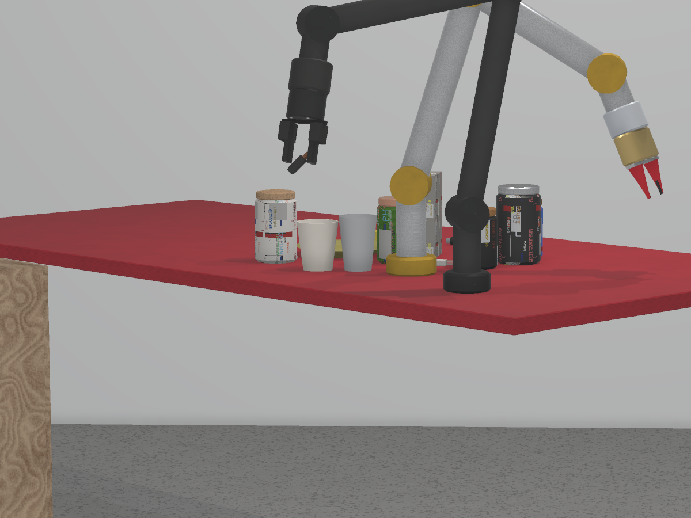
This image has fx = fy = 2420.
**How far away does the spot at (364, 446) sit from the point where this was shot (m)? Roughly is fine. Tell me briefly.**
Approximately 7 m.

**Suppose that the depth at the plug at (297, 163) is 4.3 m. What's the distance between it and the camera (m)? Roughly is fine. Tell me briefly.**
You said it's 4.3 m.

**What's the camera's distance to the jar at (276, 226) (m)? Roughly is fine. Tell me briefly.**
4.8 m from the camera.

